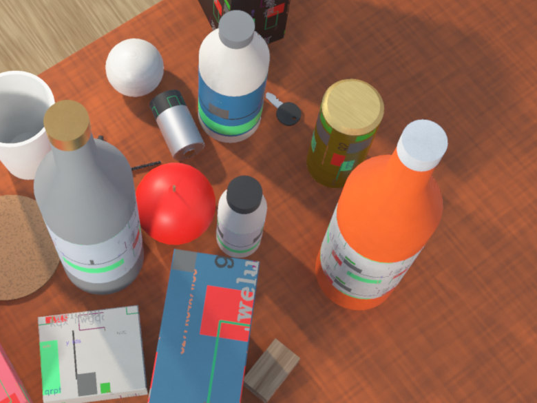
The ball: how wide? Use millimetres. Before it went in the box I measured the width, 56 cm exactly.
About 56 mm, going by the photo. Is 56 cm a typo?
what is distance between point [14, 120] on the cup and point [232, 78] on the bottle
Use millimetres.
226 mm
